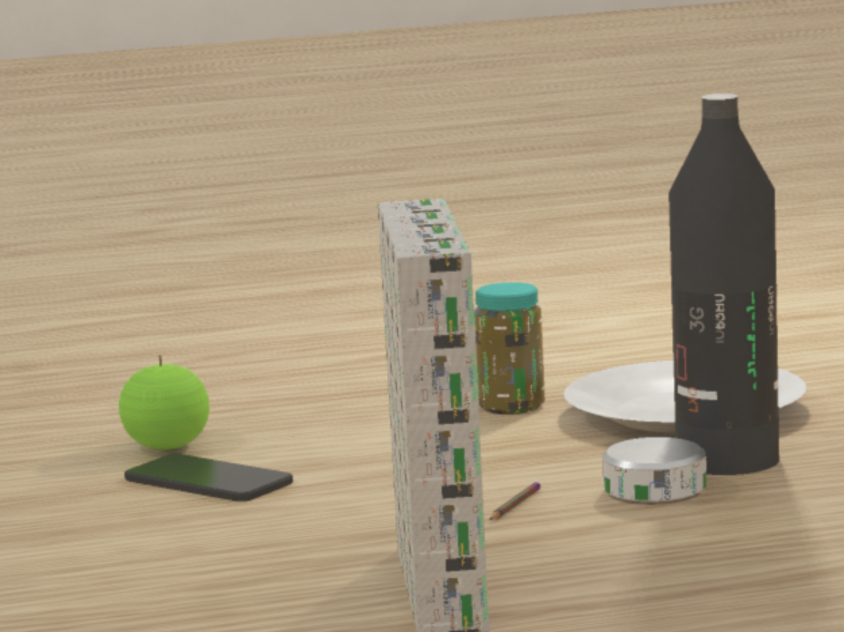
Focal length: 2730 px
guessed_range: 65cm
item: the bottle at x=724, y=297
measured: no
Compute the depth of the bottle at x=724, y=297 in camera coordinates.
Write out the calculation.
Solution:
Physical size ≈ 8.6 cm
Edge pixels: (672, 285), (776, 282)
Apparent size = √((776 − 672)² + (285 − 282)²) = 104 px
Depth = focal length × physical size ÷ apparent size = 2730 × 8.6 ÷ 104 = 225.8 cm
